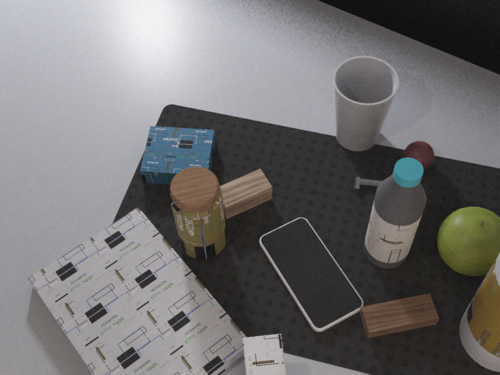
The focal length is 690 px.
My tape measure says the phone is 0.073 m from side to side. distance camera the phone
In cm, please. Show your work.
Physical size ≈ 7.3 cm (as stated)
Edges: (287, 288), (334, 258)
Size in pixels = √((334 - 287)² + (288 - 258)²) = 56 px
Depth = focal length × physical size / size in pixels = 690 × 7.3 / 56 = 89.9 cm
